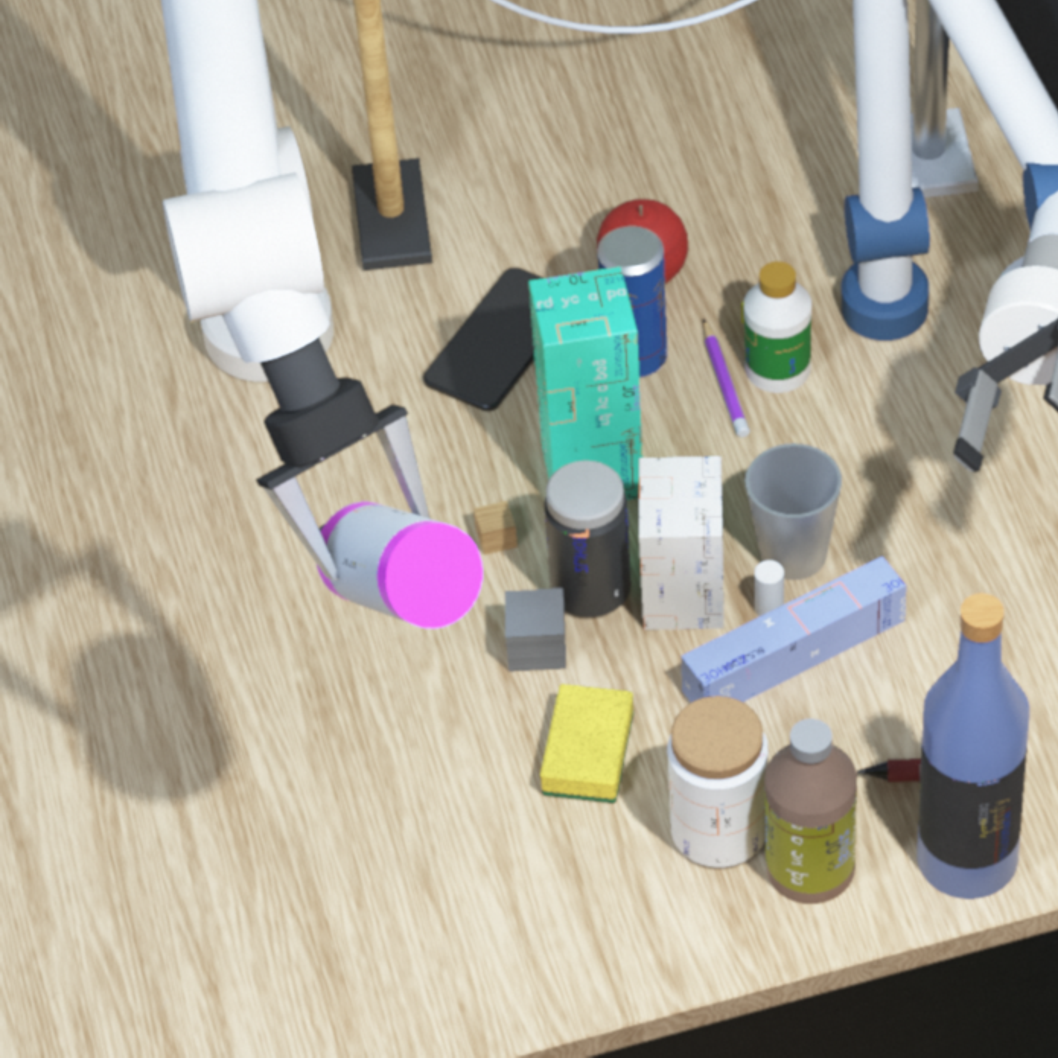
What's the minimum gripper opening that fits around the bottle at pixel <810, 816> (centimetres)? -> 6
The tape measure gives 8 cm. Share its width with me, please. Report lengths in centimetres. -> 8
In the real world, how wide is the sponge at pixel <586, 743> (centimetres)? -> 7
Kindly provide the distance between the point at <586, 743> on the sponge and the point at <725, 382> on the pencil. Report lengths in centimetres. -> 48
